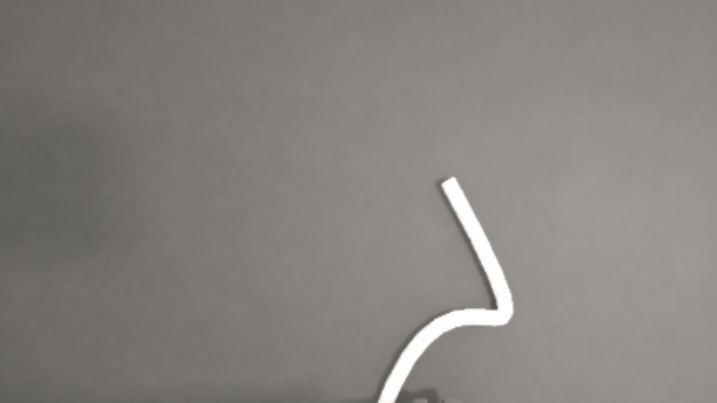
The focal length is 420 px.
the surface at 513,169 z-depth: 0.142 metres
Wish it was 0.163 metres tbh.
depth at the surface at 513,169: 0.142 metres
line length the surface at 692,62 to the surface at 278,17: 0.147 metres
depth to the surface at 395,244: 0.145 metres
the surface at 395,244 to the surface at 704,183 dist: 0.113 metres
